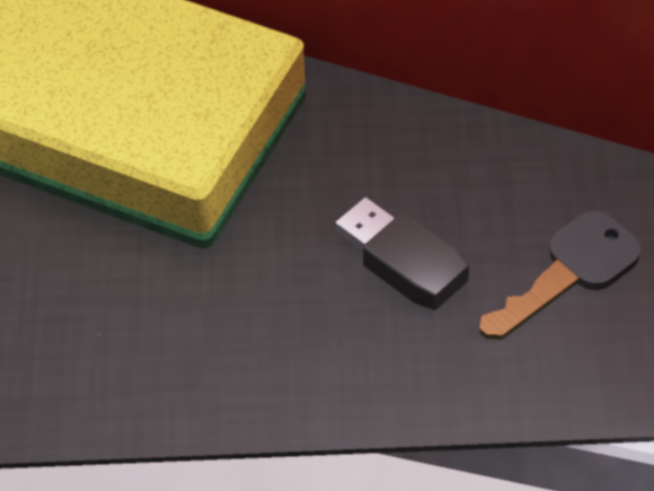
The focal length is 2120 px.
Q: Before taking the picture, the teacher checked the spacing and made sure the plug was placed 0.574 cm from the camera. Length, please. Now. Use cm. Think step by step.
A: 0.574 cm can't be right, so I'll go by the picture.
Depth ≈ 57.4 cm
Edge pixels: (347, 212), (456, 291)
Apparent size = √((456 - 347)² + (291 - 212)²) = 135 px
True size = depth · apparent size / focal length = 57.4 · 135 / 2120 = 3.7 cm
